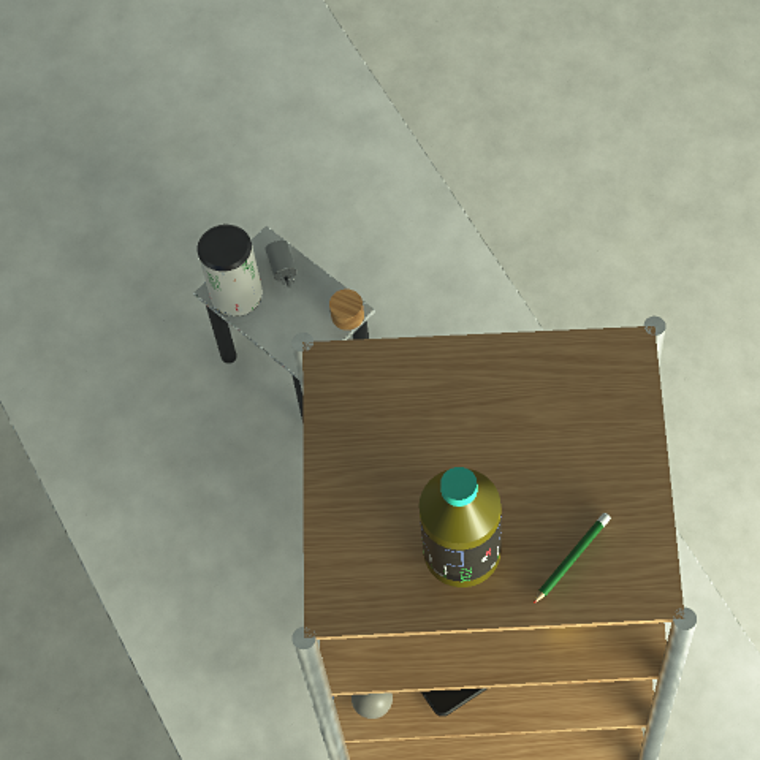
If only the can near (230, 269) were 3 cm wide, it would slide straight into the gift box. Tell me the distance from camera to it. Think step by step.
Actual size ~ 6.3 cm
Edge pixels: (205, 276), (255, 263)
Size in pixels = sqrt((255 - 205)**2 + (276 - 263)**2) = 52 px
Focal length ~ 1830 px
Distance = focal length * actual size / size in pixels = 1830 * 6.3 / 52 = 221.7 cm
